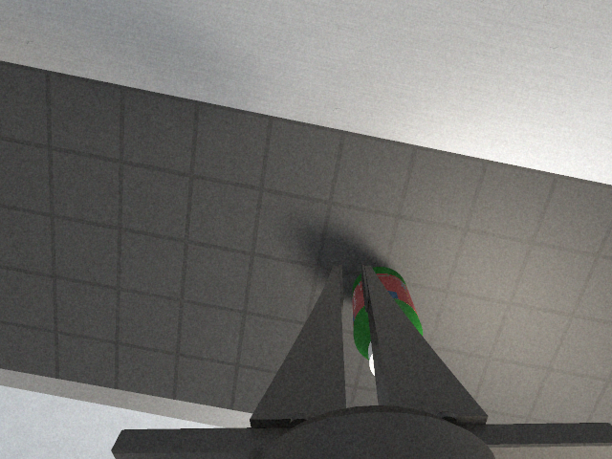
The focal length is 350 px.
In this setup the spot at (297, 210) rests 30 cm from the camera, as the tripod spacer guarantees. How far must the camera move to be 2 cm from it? 28 cm
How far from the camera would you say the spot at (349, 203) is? roughly 29.3 cm
